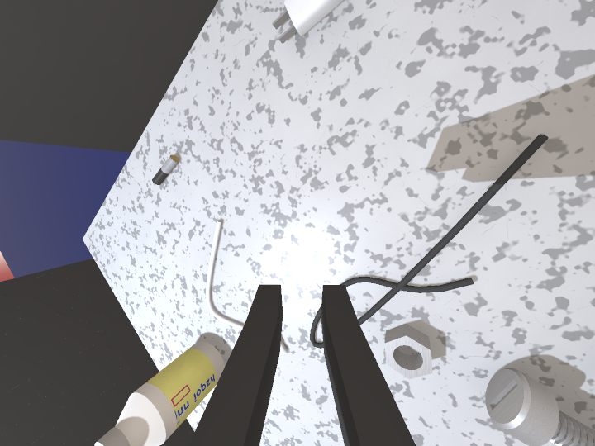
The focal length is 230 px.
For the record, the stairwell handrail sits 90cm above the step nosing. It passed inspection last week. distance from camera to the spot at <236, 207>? 23.9cm.
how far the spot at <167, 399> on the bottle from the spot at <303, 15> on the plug 35.7cm.
